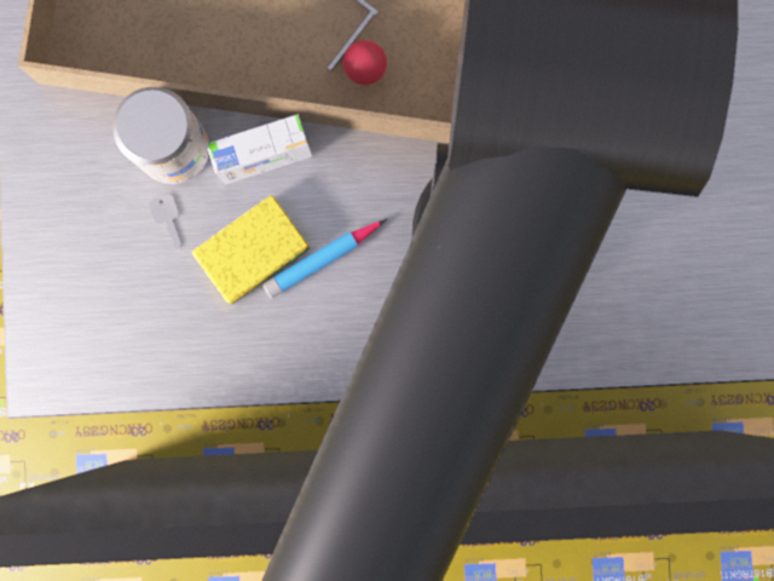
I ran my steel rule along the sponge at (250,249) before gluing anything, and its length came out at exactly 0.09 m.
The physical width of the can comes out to 0.06 m.
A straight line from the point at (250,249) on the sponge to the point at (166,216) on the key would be 0.09 m long.
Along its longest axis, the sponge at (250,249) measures 0.09 m.
